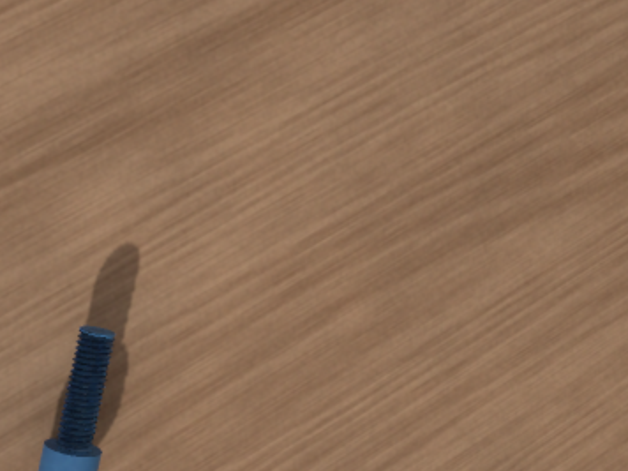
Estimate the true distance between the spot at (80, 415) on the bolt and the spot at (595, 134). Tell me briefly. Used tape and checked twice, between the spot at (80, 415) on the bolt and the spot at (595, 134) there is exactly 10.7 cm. 10.7 cm
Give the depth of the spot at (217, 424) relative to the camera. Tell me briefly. That's 17.4 cm.
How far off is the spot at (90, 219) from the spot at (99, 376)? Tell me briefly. I get 2.5 cm.
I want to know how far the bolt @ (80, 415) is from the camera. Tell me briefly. It's 15.9 cm away.
